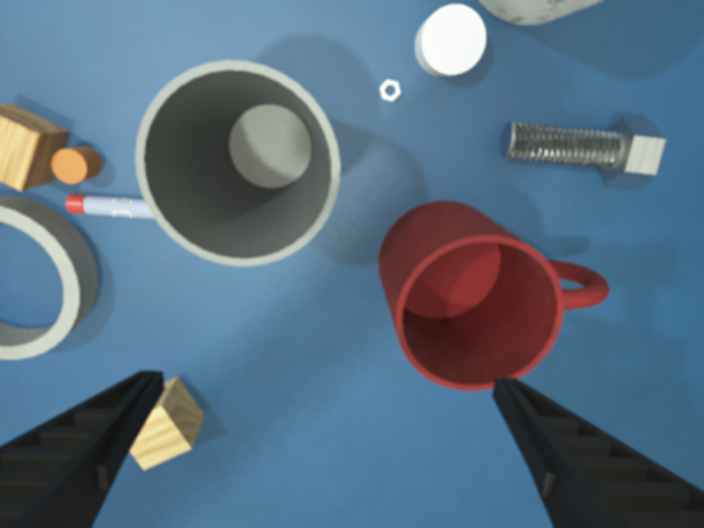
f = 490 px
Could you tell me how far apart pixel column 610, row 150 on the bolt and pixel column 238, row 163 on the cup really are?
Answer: 7.9 inches
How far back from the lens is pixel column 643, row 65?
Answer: 10.8 inches
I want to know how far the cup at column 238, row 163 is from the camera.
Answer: 10.9 inches
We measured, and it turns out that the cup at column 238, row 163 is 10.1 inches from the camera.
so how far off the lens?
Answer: 10.1 inches
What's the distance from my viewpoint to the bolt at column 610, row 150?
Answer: 9.7 inches
